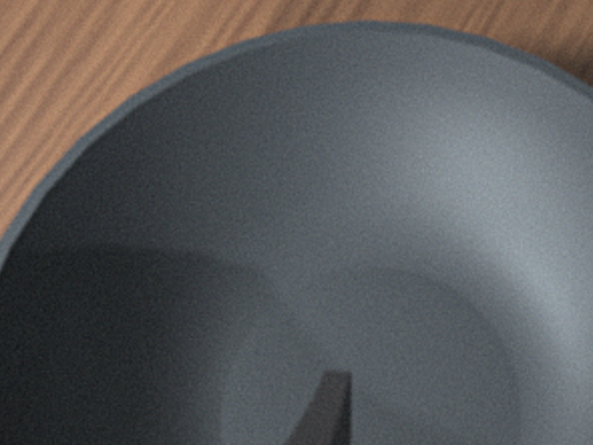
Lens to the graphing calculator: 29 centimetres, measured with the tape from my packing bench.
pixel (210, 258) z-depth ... 28.7 centimetres.
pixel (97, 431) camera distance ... 27 centimetres.
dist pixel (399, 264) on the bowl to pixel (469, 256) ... 1.7 centimetres.
